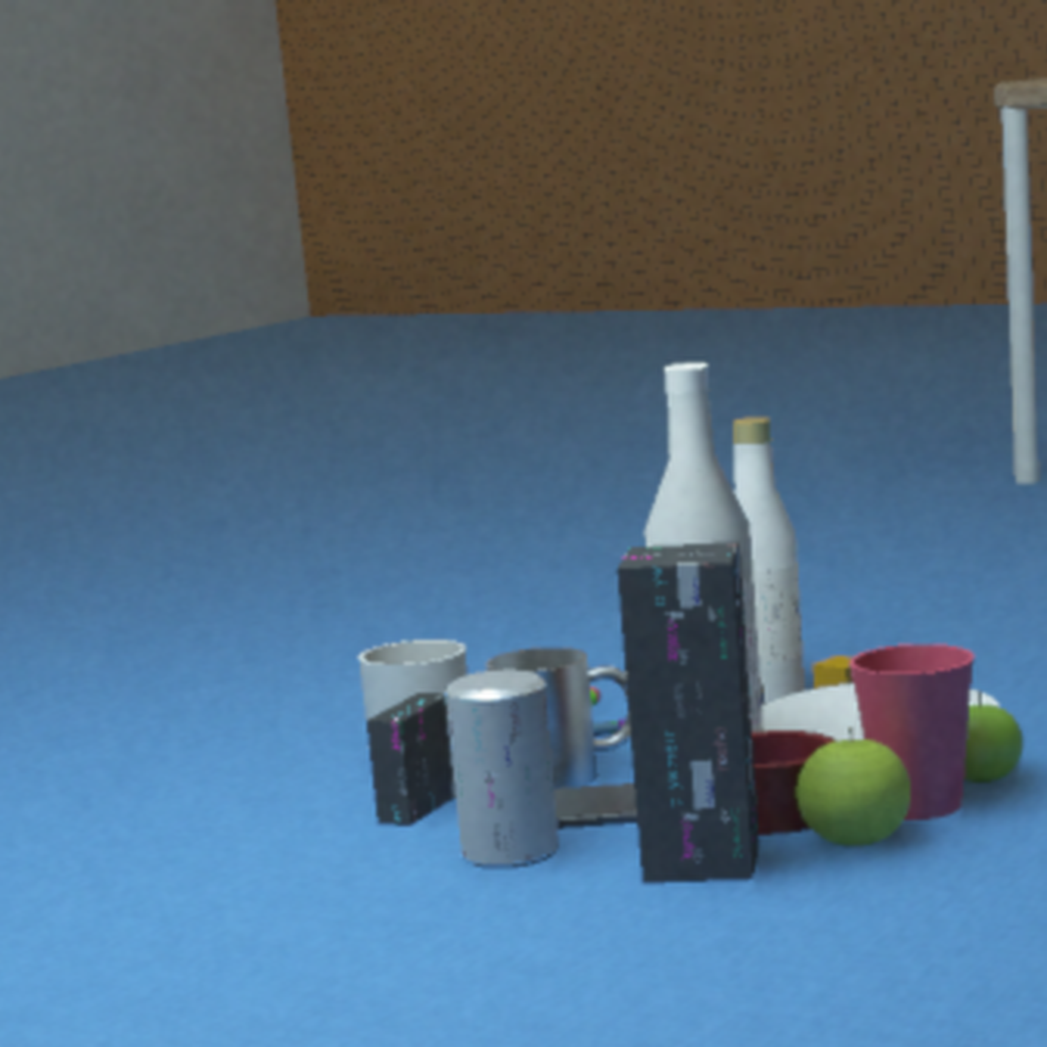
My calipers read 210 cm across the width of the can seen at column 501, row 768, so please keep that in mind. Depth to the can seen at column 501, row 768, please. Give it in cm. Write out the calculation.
210 cm can't be right, so I'll go by the picture.
Physical size ≈ 6.3 cm
Edge pixels: (456, 774), (552, 765)
Size in pixels = √((552 - 456)² + (774 - 765)²) = 96 px
Focal length ≈ 2460 px
Depth = focal length · physical size / size in pixels = 2460 · 6.3 / 96 = 161.4 cm
